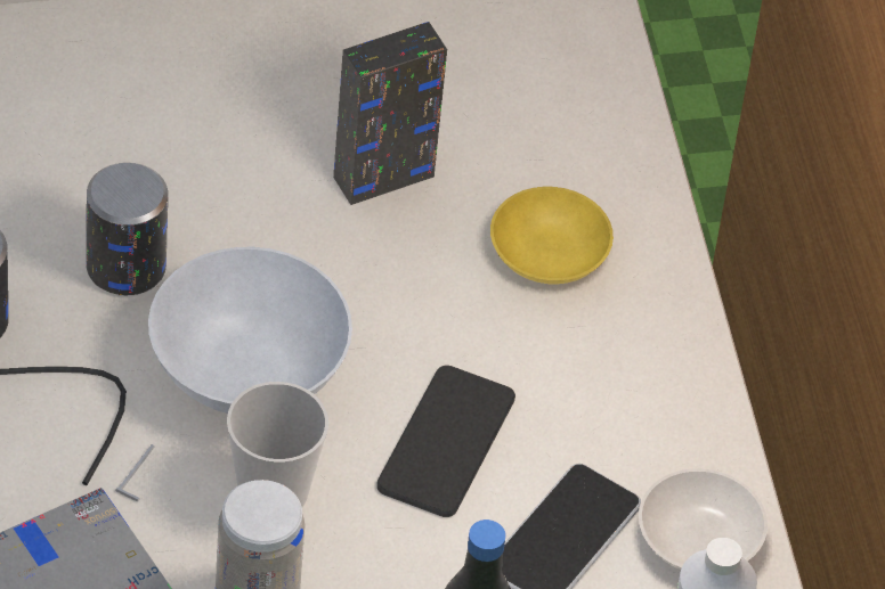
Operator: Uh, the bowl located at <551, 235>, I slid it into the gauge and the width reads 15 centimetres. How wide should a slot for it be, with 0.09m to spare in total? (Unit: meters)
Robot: 0.24m.
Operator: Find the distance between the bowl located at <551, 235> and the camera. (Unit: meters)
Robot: 5.27m.
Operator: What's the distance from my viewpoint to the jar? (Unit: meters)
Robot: 4.79m.
